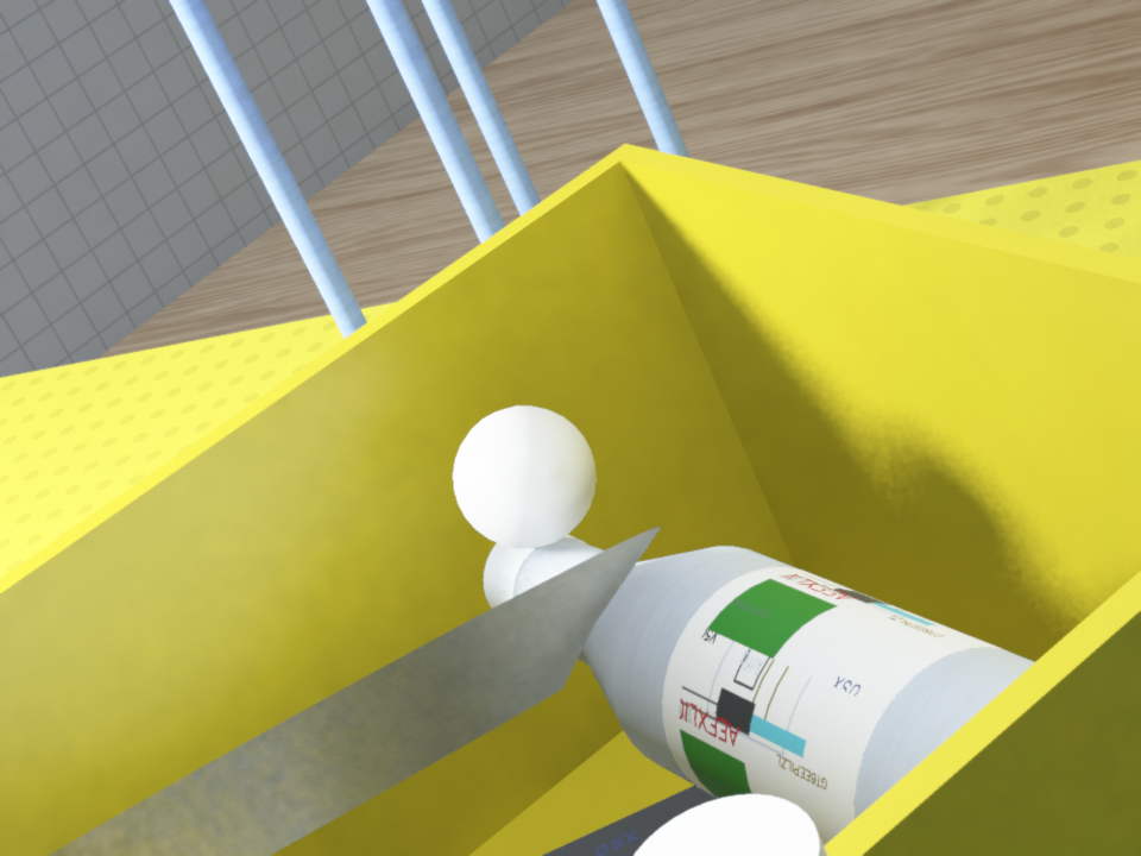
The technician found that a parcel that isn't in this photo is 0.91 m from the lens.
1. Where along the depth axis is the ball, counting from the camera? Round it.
0.63 m
